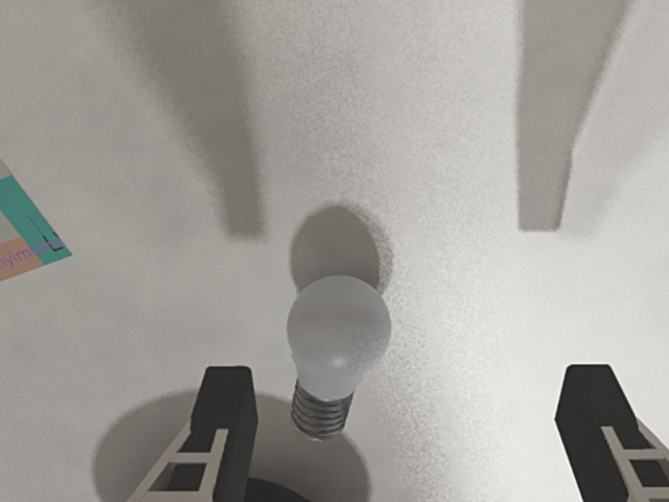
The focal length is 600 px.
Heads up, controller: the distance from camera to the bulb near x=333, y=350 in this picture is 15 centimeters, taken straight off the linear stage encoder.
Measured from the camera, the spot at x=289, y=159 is 15 centimeters away.
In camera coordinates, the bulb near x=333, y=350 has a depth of 15 centimeters.
